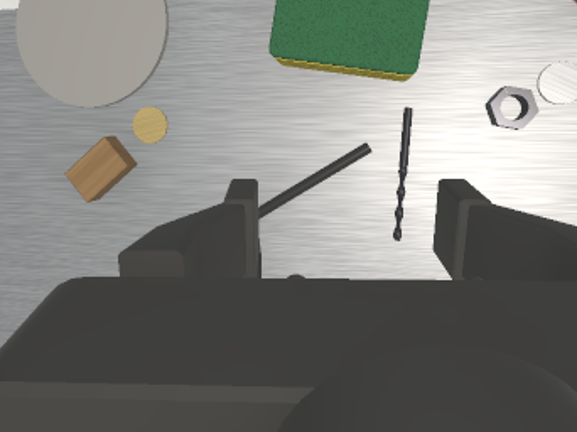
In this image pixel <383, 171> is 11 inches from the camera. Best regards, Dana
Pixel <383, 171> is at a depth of 11 inches.
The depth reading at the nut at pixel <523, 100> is 10 inches.
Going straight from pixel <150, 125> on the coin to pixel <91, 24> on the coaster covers 3 inches.
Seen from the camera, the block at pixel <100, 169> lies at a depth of 11 inches.
